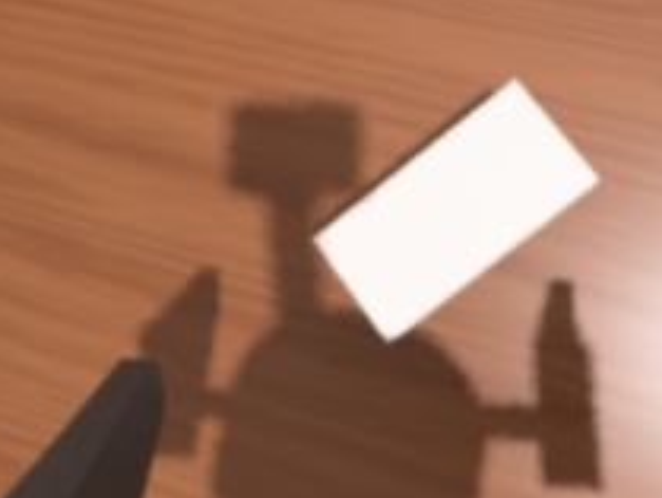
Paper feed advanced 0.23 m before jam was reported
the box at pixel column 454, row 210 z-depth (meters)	0.19
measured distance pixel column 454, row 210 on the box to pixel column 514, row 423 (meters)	0.07
